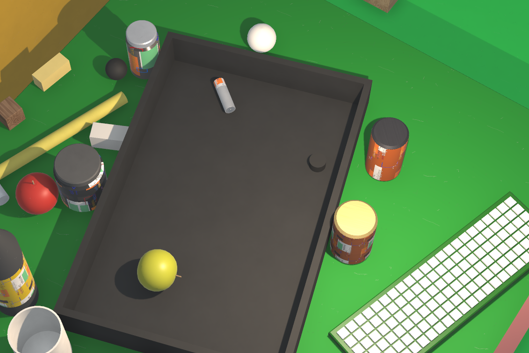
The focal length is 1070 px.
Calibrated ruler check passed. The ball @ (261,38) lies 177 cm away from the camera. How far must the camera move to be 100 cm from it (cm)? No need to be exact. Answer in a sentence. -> It works out to 77 cm.
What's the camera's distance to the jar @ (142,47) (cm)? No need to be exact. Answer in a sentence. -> In camera coordinates, the jar @ (142,47) has a depth of 171 cm.
